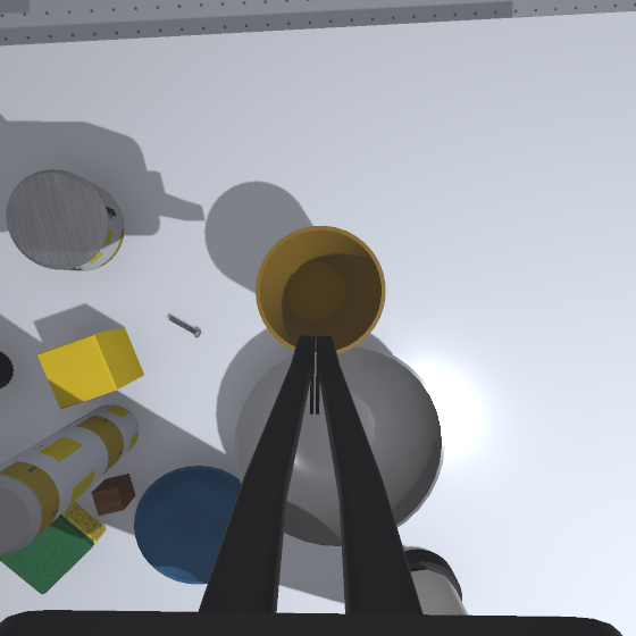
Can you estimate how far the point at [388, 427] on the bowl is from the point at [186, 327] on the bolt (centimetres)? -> It's about 22.7 centimeters.
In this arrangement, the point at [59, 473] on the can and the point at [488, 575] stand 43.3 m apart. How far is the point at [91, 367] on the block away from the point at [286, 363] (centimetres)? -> roughly 16.4 centimeters
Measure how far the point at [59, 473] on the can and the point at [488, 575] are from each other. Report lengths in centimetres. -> That 43.3 m doesn't fit this picture. I'd estimate 43.3 centimeters.
